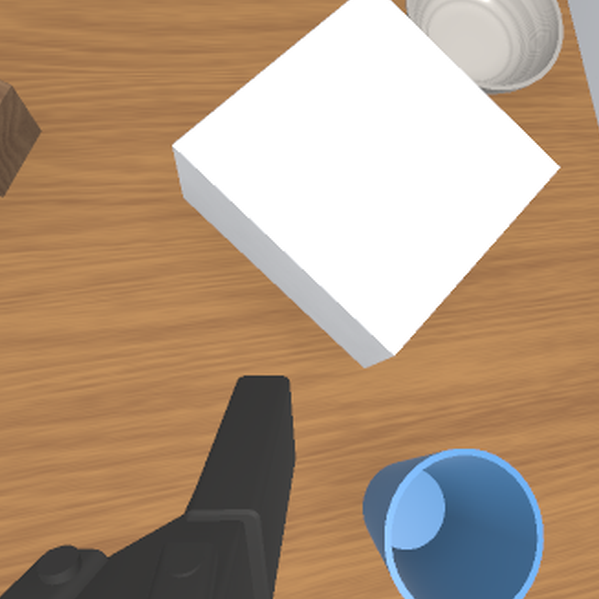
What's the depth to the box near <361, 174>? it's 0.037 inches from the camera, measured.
That 0.037 inches doesn't fit this picture. I'd estimate 10.9 inches.
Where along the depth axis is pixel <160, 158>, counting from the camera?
~13.2 inches.
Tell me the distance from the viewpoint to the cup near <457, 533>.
~11.2 inches.
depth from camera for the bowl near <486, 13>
~15.1 inches.
